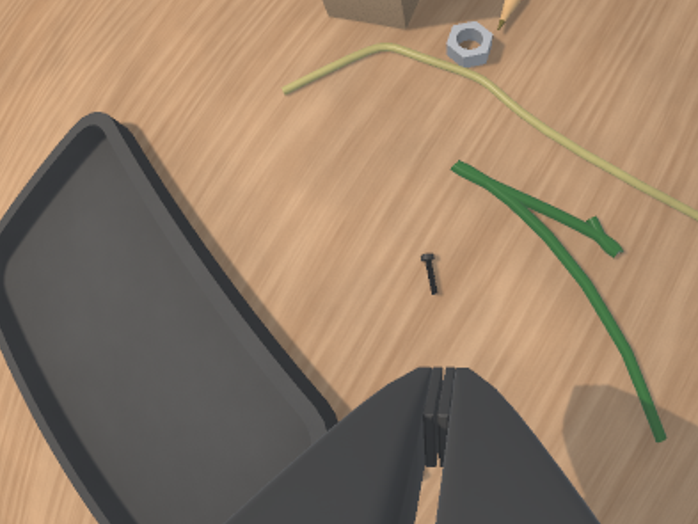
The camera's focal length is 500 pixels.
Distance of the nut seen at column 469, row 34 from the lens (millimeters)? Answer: 216
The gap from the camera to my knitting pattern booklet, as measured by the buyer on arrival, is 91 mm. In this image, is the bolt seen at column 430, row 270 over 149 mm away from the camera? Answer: yep
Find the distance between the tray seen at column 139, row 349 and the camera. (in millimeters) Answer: 230
